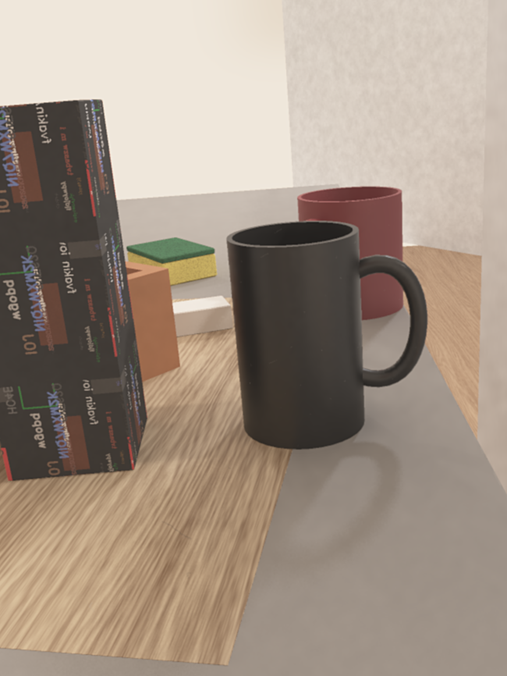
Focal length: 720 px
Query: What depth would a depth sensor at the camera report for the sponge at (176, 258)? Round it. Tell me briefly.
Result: I'd say 30 inches.
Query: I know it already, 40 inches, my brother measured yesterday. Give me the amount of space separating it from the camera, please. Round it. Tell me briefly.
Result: No need to estimate: it's 40 inches.
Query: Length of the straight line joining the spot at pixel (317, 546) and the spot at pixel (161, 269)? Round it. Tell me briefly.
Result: 14 inches
